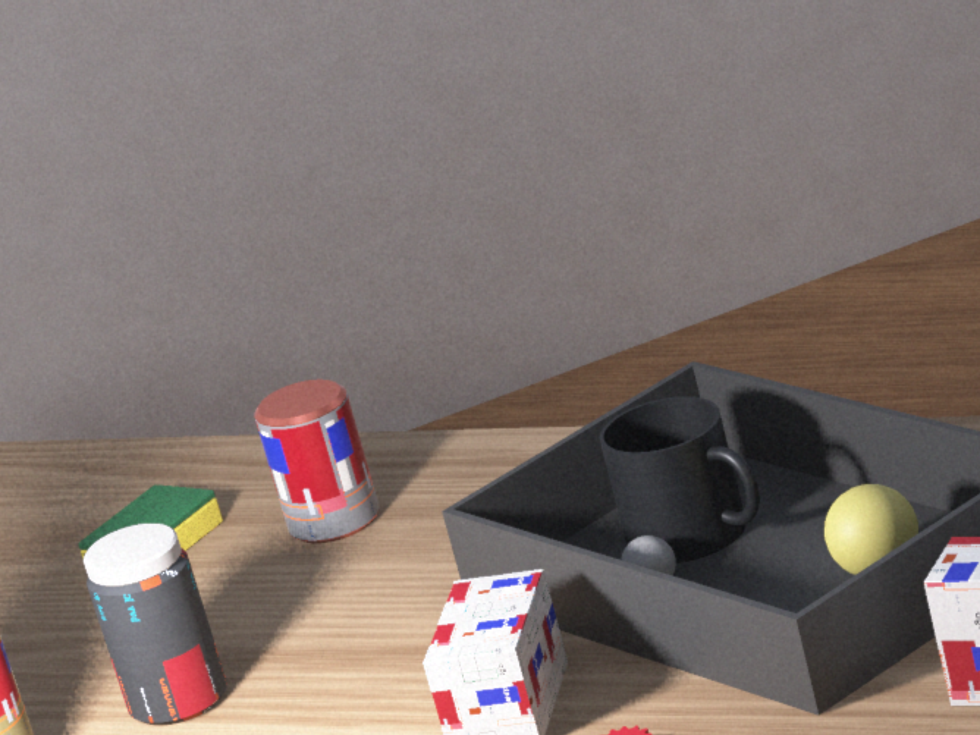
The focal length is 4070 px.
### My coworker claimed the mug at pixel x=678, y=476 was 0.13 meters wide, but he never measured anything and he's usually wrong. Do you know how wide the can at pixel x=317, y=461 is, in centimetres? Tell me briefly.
Maybe 7 cm.

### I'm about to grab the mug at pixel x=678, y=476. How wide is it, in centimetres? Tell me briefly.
Something like 10 cm.

